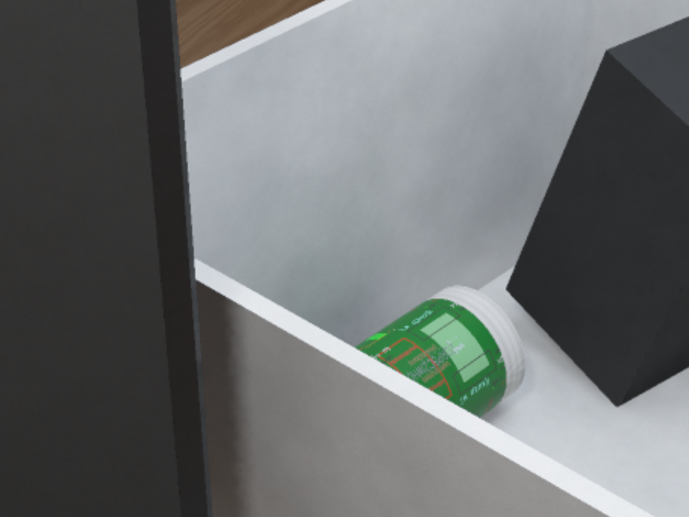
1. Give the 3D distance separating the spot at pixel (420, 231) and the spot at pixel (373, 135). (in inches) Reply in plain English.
Somewhere around 3in.
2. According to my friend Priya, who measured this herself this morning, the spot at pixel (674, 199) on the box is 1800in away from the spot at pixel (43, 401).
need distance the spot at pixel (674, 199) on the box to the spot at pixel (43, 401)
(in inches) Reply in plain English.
That 1800in doesn't fit this picture. I'd estimate 14in.
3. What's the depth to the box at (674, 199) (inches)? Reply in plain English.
I'd say 31in.
